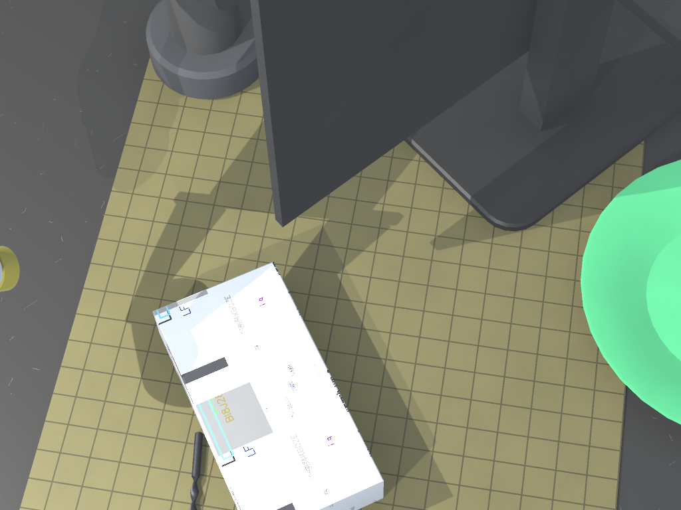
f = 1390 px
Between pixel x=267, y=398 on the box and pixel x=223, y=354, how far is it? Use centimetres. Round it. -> roughly 5 centimetres
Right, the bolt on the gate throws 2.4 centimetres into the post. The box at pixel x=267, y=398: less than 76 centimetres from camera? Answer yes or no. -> no
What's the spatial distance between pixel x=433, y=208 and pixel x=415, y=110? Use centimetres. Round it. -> Around 12 centimetres, point to point.
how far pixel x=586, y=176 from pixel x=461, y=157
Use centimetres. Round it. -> ~10 centimetres
